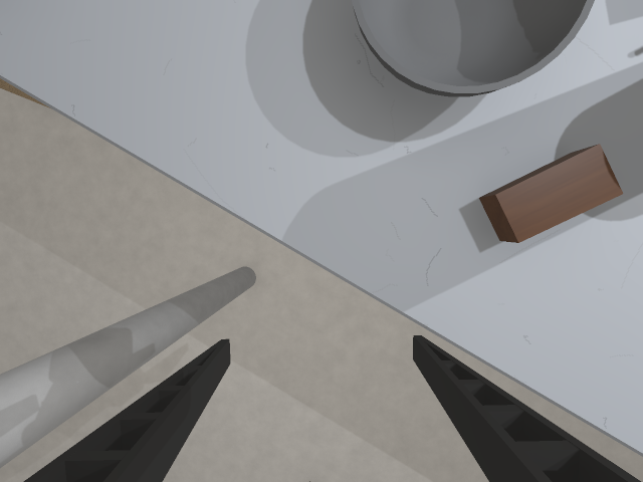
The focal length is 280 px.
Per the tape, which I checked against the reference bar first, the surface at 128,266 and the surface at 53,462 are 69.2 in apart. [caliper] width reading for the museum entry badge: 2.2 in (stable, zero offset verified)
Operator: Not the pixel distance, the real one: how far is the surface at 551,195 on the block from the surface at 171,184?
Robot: 65.1 in
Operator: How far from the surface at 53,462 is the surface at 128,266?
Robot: 69.2 in
